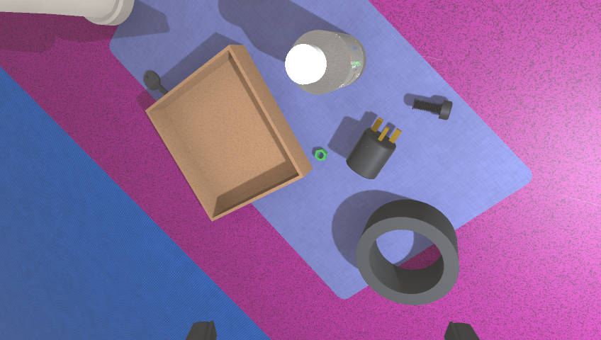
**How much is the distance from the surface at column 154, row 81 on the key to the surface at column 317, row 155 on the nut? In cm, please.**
24.2 centimeters

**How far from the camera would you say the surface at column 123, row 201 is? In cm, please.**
157.6 centimeters

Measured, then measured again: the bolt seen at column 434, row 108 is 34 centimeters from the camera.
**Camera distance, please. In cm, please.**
34 centimeters

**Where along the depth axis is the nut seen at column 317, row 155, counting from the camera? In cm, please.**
40.6 centimeters

